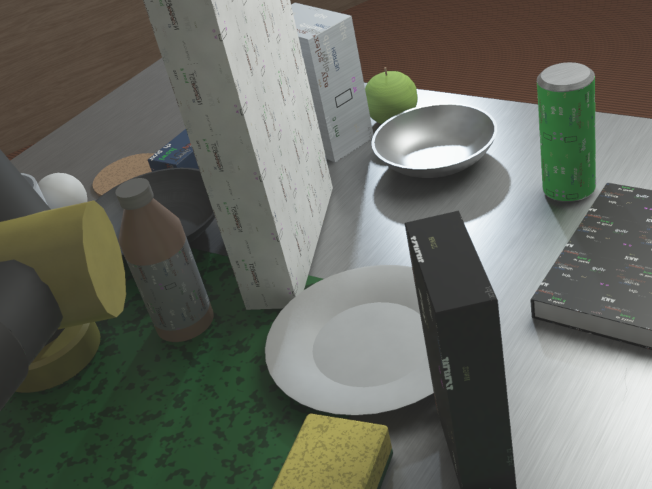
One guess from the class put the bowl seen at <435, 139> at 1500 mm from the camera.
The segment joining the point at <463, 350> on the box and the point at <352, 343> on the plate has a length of 246 mm.
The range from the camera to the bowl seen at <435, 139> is 1012 mm.
